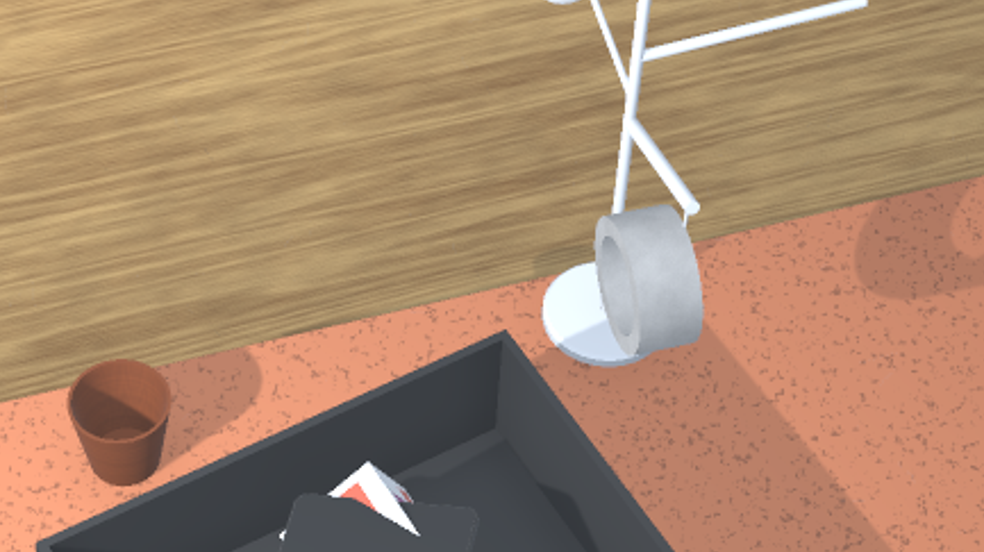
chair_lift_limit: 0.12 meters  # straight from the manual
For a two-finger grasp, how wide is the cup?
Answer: Around 0.07 meters, I'd say.
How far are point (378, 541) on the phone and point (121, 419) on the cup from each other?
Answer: Around 0.28 meters, point to point.
